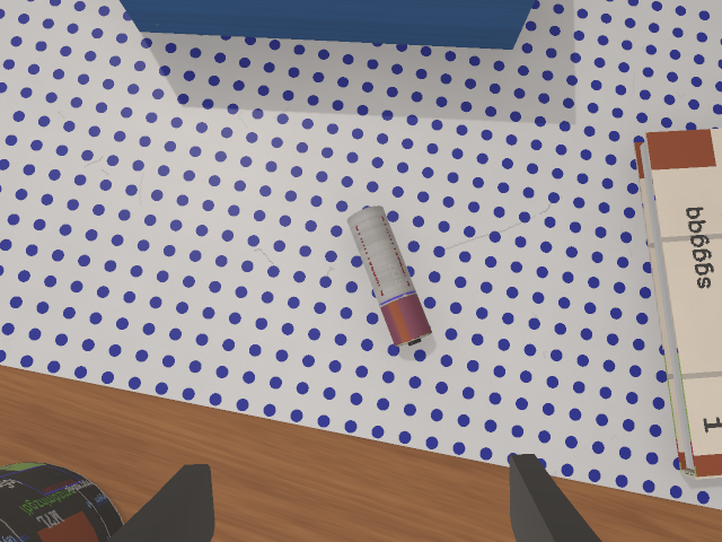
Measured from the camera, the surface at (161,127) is 24 cm away.
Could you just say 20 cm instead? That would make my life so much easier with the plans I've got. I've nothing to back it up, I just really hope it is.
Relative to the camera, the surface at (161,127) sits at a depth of 24 cm.
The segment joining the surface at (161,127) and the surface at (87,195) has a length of 4 cm.
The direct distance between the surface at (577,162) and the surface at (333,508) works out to 16 cm.
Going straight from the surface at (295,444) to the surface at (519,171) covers 13 cm.
